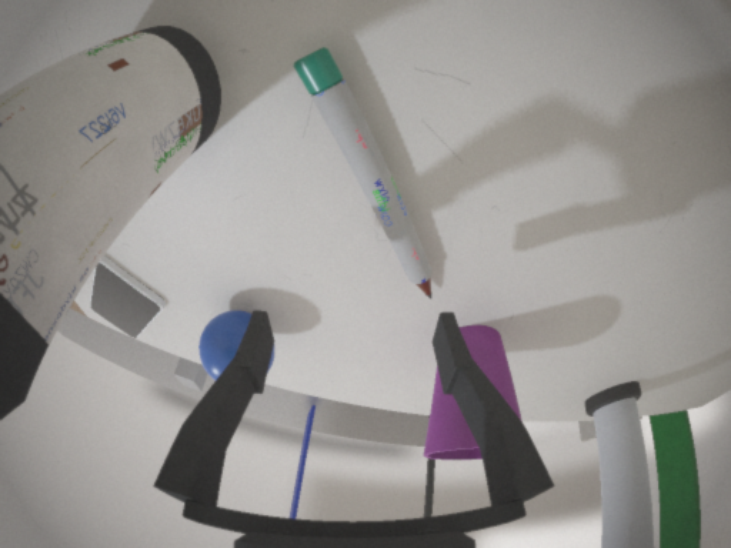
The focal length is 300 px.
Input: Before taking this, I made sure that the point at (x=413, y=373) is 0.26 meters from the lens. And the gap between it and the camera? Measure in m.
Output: 0.26 meters
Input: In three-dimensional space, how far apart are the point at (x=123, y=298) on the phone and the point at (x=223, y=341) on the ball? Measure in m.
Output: 0.142 meters
